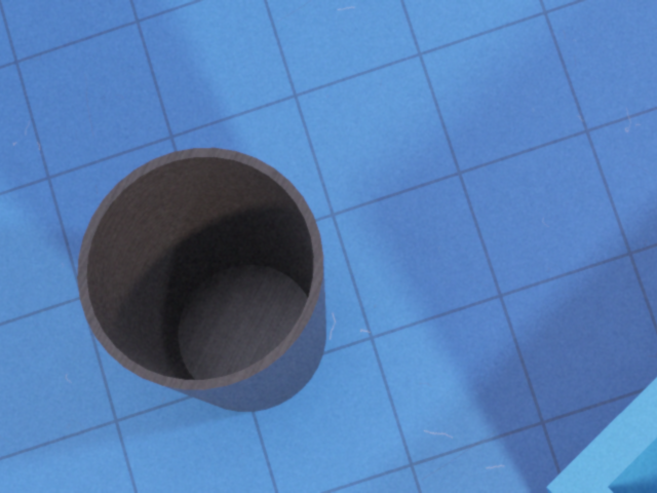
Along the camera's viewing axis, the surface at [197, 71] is 845 millimetres out.
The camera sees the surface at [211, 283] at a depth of 820 millimetres.
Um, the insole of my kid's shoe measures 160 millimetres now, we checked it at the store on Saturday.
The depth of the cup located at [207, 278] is 821 millimetres.
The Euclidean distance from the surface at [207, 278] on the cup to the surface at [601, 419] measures 141 millimetres.
